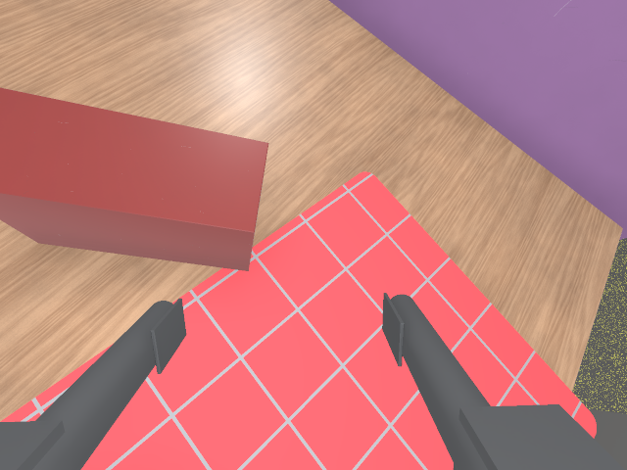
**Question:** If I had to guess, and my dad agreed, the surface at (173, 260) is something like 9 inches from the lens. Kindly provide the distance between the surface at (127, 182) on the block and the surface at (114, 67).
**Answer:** Around 7 inches.

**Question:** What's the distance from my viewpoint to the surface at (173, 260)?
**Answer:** Around 8.6 inches.

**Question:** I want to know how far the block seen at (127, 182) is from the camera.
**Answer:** Around 6.1 inches.

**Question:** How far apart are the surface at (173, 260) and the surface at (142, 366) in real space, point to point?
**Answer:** Around 5.3 inches.

